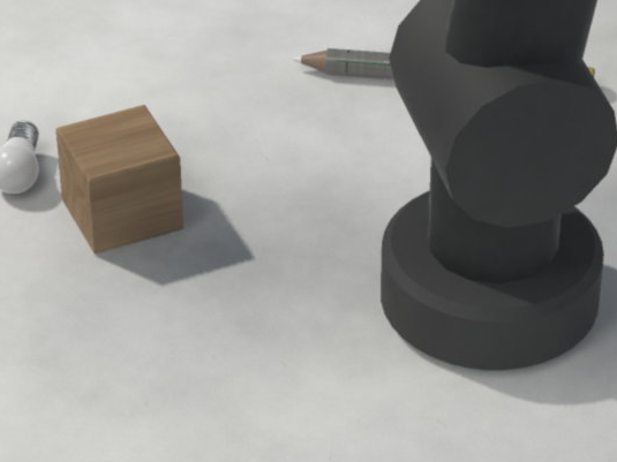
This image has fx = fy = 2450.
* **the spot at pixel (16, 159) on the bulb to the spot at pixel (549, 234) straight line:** 253mm.
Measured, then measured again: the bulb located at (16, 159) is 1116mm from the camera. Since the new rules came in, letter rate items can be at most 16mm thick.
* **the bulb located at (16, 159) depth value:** 1116mm.
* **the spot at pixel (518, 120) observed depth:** 958mm.
